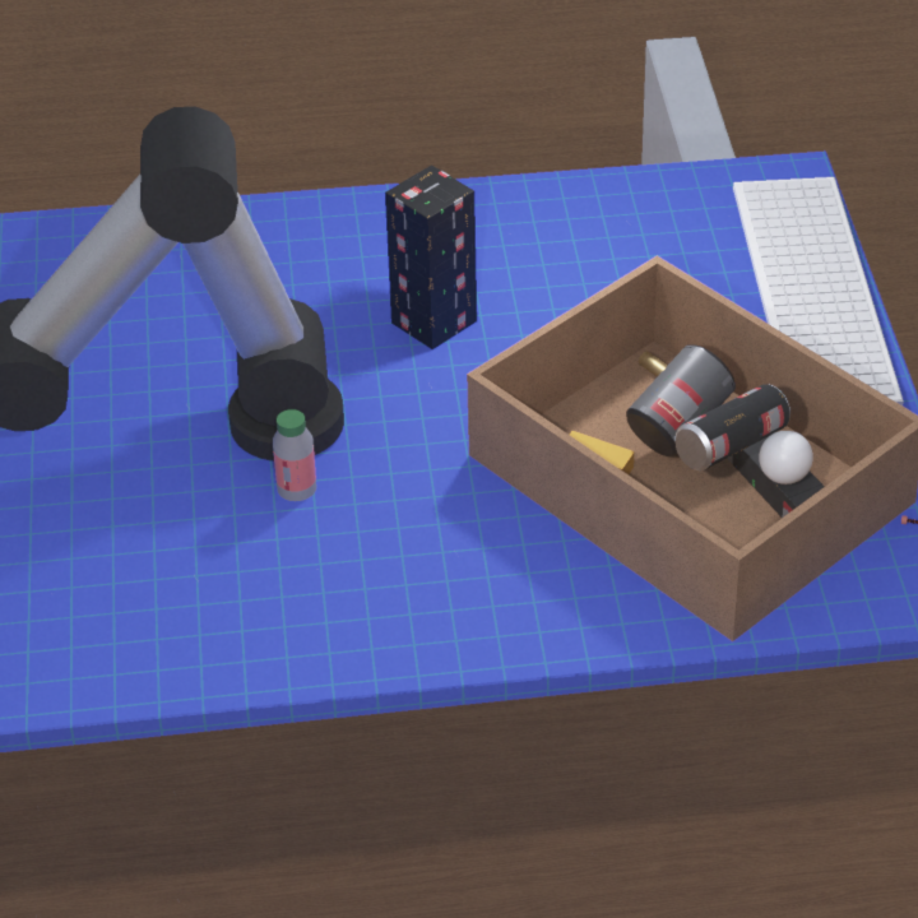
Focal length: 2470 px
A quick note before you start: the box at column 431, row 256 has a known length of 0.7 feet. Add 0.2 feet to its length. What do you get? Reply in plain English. That comes to 0.9 feet.
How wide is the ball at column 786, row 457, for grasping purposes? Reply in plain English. The physical width of the ball at column 786, row 457 comes out to 0.2 feet.
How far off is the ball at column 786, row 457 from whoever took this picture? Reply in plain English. Seen from the camera, the ball at column 786, row 457 lies at a depth of 8.6 feet.
